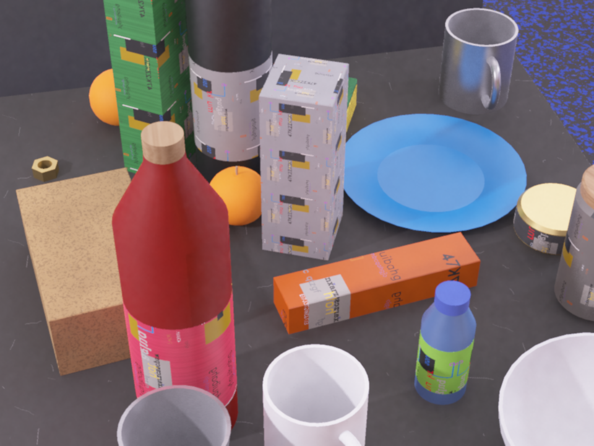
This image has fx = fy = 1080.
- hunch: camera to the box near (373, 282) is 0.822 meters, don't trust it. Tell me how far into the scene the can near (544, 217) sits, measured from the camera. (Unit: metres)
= 1.13
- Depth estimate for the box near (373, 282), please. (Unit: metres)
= 1.055
